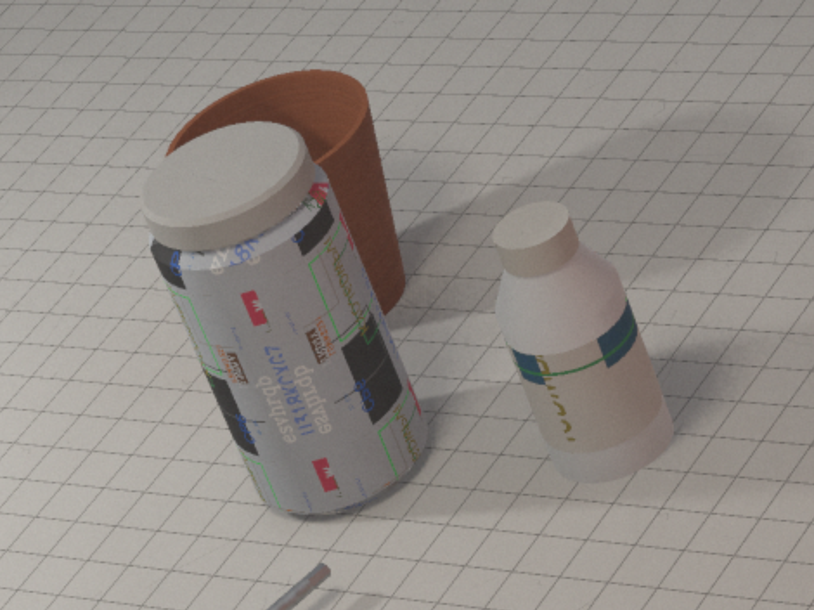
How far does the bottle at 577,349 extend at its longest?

11 cm.

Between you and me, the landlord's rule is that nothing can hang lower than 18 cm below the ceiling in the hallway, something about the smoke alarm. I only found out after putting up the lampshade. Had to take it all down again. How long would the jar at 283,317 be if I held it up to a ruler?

16 cm.

